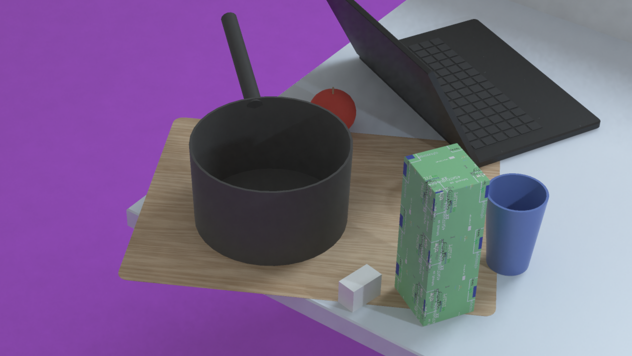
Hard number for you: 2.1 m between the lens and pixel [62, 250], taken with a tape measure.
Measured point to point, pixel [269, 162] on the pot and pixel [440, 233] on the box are 0.3 m apart.
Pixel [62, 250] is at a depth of 2.1 m.
